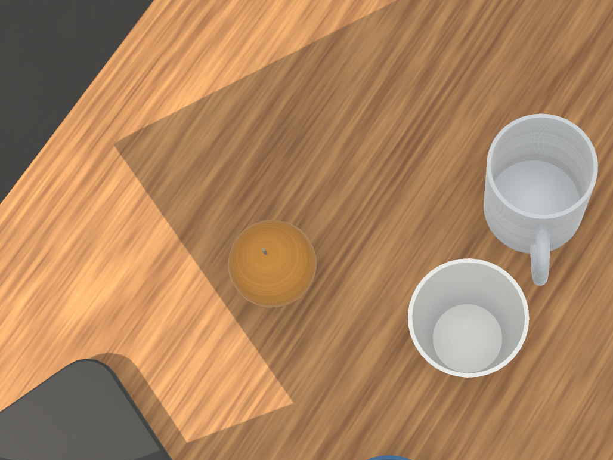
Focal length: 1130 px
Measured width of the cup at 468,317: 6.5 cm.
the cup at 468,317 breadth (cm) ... 6.5
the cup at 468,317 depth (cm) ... 67
